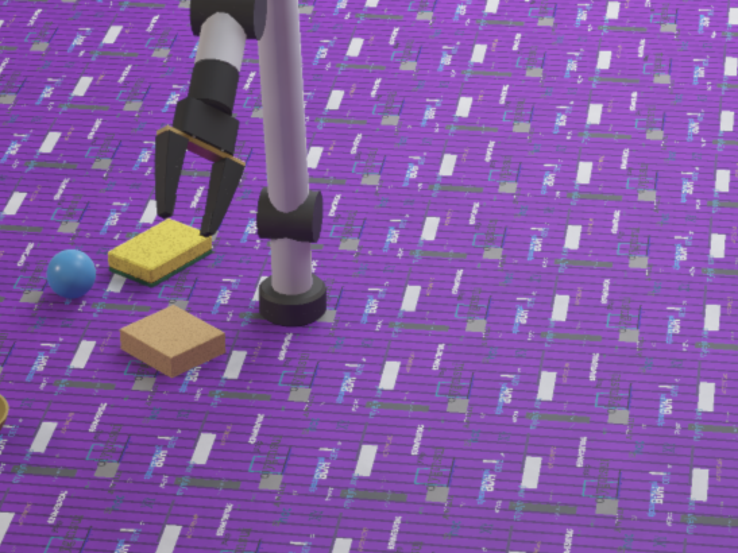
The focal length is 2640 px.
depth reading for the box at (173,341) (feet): 9.6
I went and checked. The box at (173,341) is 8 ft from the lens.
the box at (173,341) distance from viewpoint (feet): 8
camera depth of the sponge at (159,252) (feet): 8.5
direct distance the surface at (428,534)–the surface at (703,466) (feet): 0.9
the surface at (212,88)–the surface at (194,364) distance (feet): 1.3
